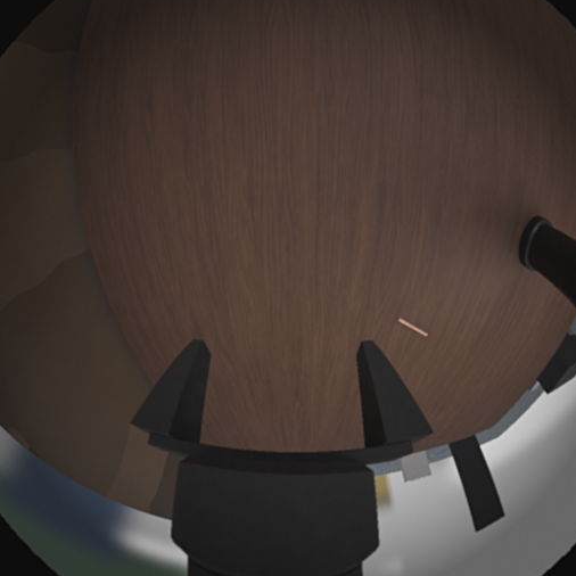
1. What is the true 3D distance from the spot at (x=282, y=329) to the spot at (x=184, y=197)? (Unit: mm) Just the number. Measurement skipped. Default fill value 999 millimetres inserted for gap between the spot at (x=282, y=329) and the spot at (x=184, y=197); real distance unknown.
206
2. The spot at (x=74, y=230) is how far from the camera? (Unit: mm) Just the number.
250
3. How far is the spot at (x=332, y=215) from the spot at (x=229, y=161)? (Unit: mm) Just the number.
122
